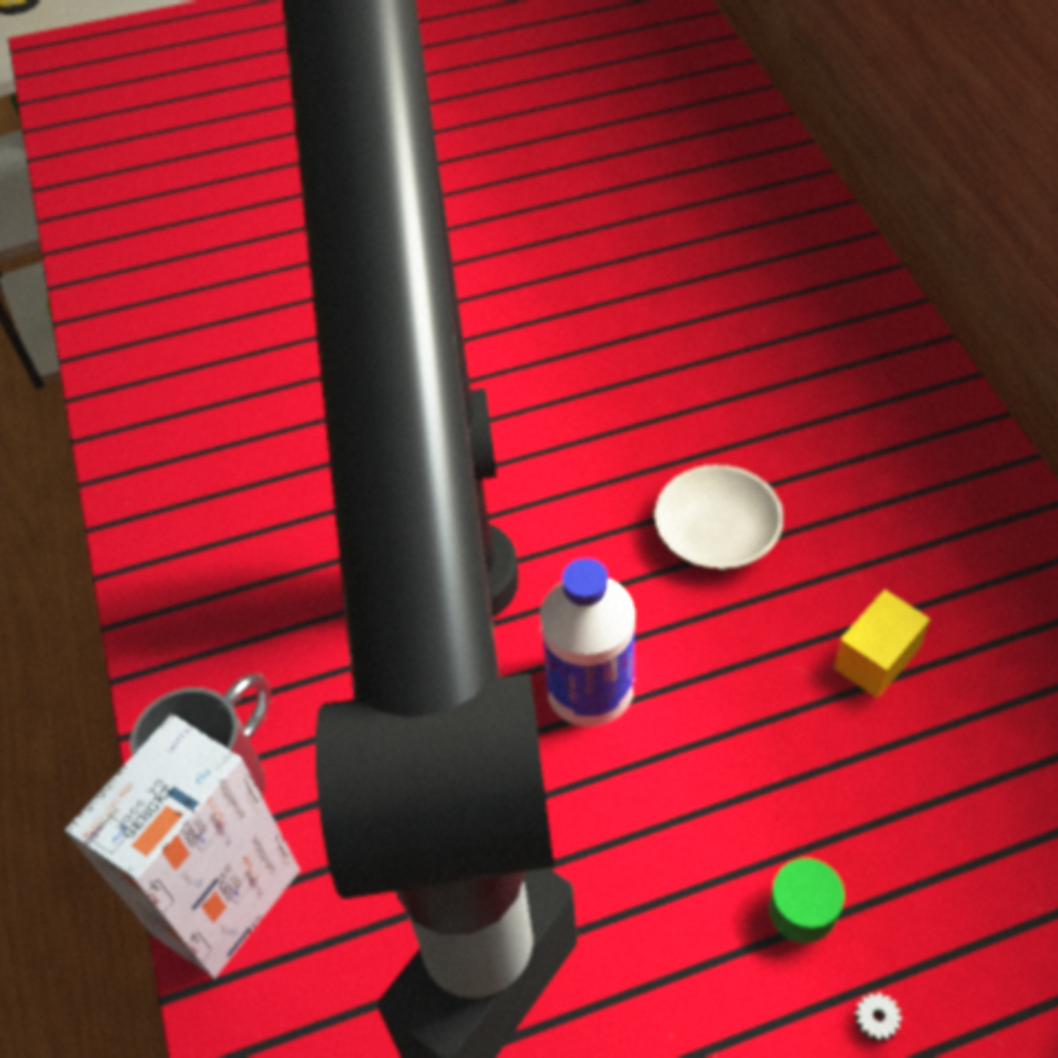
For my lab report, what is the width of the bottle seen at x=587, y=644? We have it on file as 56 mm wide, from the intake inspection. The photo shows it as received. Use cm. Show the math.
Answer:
True size = 5.6 cm, as given
No estimate is needed, so the answer is 5.6 cm.
